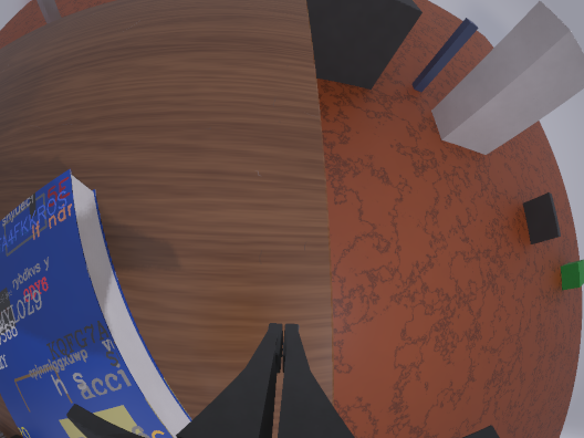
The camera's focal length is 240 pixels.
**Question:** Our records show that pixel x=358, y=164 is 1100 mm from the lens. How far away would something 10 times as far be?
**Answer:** 11000 mm.

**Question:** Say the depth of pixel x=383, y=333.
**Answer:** Approximately 900 mm.

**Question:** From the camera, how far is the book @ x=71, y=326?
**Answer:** Approximately 83 mm.

